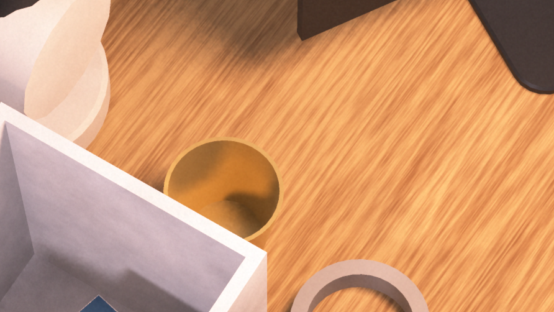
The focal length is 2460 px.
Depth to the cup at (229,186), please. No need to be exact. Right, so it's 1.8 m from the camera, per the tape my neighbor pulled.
1.8 m.

